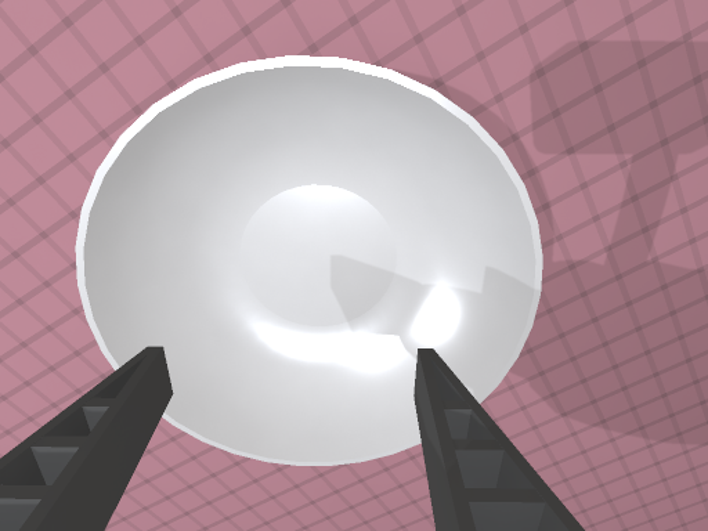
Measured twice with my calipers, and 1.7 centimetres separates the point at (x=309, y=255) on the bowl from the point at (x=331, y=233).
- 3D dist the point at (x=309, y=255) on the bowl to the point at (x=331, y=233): 1.7 centimetres
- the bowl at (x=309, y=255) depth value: 23.2 centimetres
